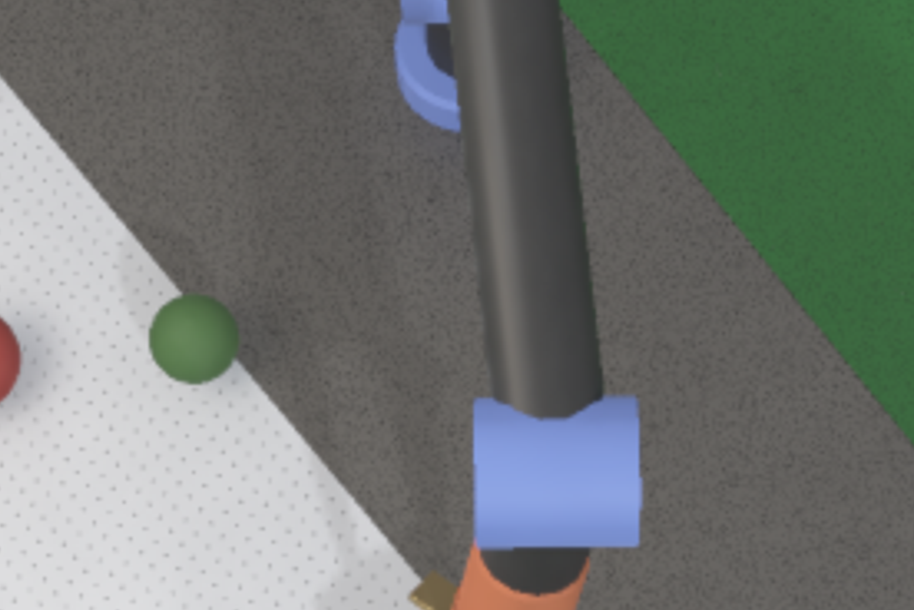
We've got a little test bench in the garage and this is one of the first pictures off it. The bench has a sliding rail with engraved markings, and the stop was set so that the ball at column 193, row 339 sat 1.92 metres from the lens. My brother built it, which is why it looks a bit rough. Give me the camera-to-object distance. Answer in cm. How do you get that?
Depth: about 192.0 cm, as given
There's nothing to calculate: the depth is 192.0 cm.
